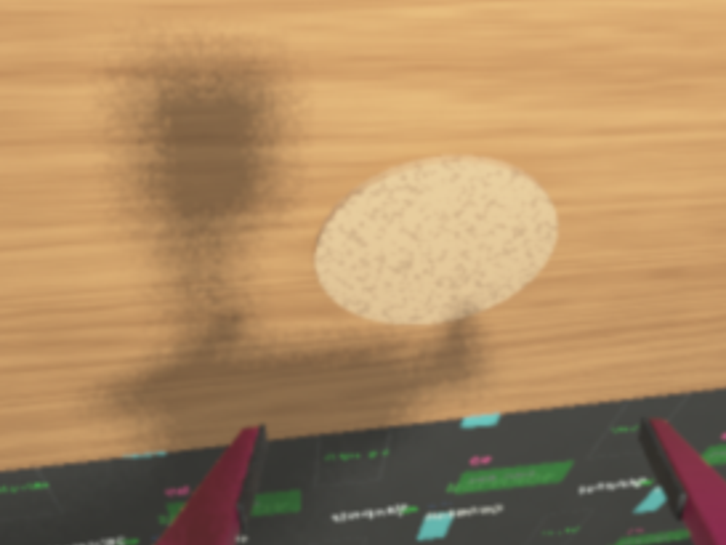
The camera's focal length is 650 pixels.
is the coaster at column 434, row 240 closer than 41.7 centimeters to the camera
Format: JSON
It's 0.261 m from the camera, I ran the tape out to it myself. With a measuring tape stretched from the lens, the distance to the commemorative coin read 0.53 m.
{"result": true}
